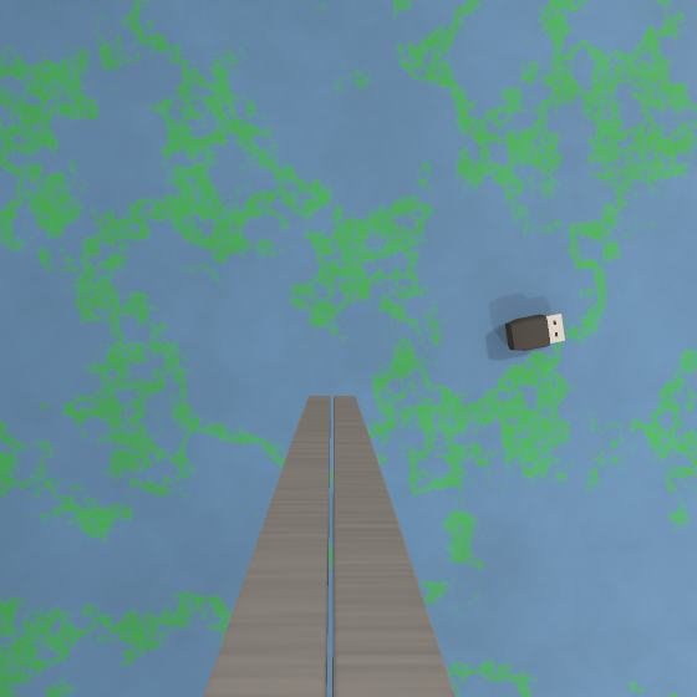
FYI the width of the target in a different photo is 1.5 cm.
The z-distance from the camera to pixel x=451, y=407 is 33.1 cm.
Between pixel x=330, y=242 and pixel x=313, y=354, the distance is 5.6 cm.
